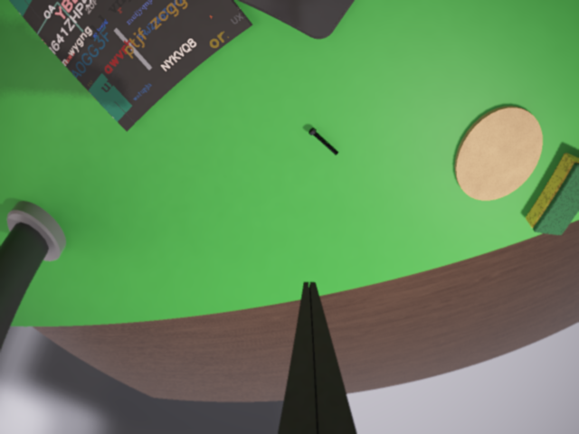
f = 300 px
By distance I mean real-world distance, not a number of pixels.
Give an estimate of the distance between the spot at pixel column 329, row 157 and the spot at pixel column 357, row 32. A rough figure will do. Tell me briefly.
It comes to 10 cm.
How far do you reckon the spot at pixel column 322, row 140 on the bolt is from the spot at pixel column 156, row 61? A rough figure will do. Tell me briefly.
Around 13 cm, point to point.
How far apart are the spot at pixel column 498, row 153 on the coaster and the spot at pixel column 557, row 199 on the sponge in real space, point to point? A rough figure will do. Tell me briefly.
About 10 cm apart.
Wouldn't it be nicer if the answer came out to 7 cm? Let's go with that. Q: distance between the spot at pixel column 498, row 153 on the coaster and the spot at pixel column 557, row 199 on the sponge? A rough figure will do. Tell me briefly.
The distance is about 10 cm.
